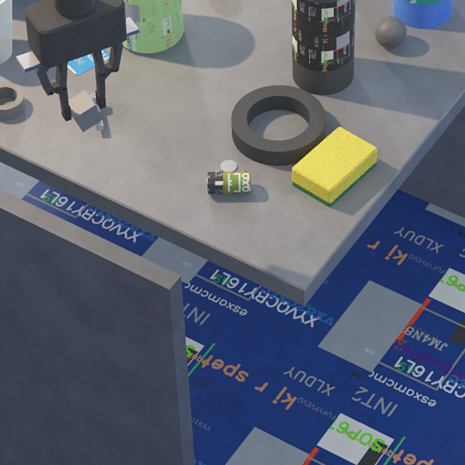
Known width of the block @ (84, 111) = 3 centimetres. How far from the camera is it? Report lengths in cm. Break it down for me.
True size ≈ 3.0 cm, as given
Endpoints: (73, 117), (94, 104)
Size in pixels = √((94 − 73)² + (117 − 104)²) = 25 px
Focal length ≈ 2010 px
Depth = focal length × true size ÷ size in pixels = 2010 × 3.0 ÷ 25 = 241.2 cm
